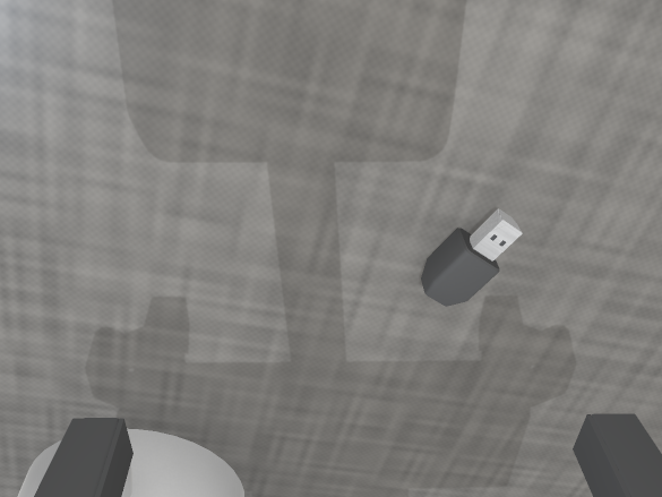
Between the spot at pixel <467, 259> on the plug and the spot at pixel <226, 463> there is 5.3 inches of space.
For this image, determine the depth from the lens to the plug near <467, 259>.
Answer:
roughly 6.6 inches
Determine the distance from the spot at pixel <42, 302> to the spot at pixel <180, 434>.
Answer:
roughly 2.9 inches
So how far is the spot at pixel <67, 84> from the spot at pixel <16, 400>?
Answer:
roughly 4.9 inches
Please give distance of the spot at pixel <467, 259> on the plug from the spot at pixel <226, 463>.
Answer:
5.3 inches
